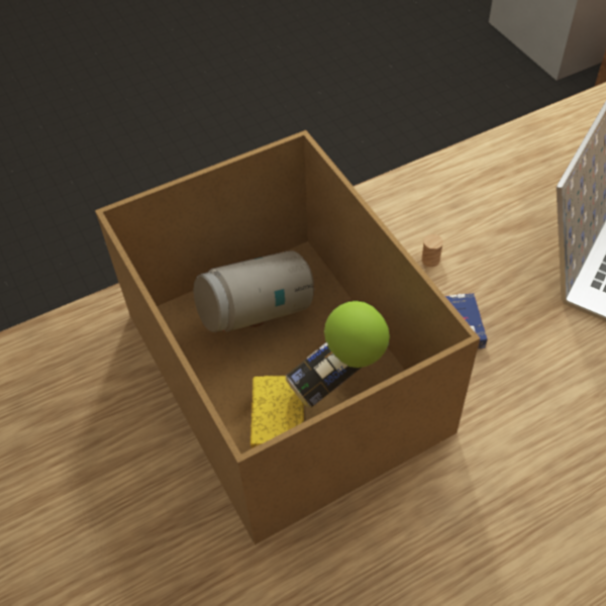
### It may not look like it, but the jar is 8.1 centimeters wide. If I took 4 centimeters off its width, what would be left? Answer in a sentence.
Going by the figure you gave, it's 4.1 centimeters.

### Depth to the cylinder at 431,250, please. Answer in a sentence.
The depth is 119.6 centimeters.

